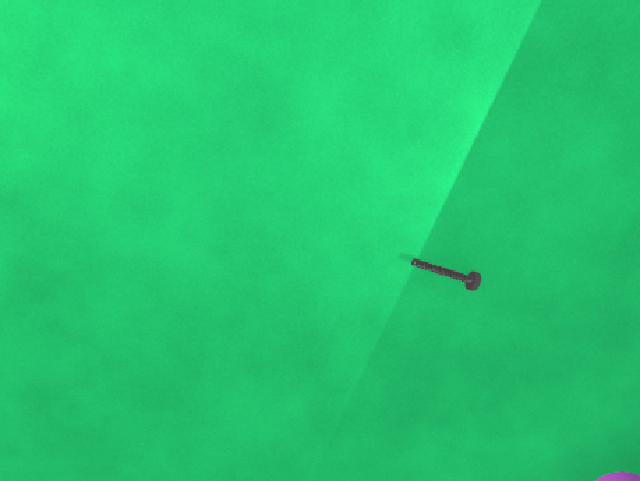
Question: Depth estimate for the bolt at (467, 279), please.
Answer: 197 millimetres

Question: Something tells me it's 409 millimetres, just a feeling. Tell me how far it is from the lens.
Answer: 197 millimetres

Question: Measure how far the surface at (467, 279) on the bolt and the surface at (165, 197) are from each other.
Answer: 113 millimetres

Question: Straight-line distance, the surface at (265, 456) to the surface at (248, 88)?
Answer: 148 millimetres

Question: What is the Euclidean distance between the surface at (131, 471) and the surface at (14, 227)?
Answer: 112 millimetres

